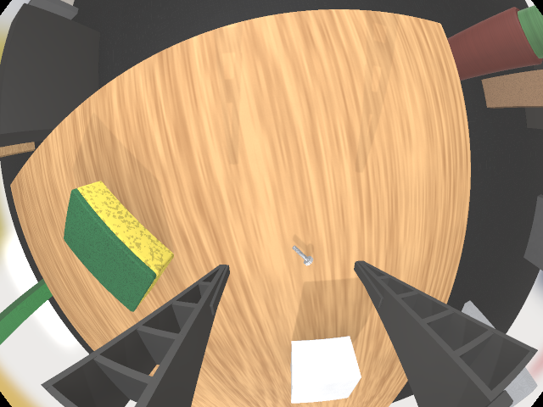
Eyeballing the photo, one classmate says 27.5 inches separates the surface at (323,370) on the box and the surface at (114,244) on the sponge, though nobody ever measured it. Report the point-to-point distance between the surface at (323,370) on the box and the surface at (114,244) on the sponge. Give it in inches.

7.8 inches.

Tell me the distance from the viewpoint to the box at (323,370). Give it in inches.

5.4 inches.

